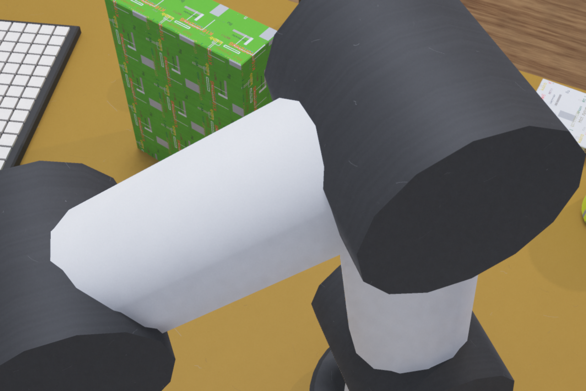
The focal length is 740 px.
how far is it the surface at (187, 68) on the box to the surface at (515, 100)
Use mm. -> 427
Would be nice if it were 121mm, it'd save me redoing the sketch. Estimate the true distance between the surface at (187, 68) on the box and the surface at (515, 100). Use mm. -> 427
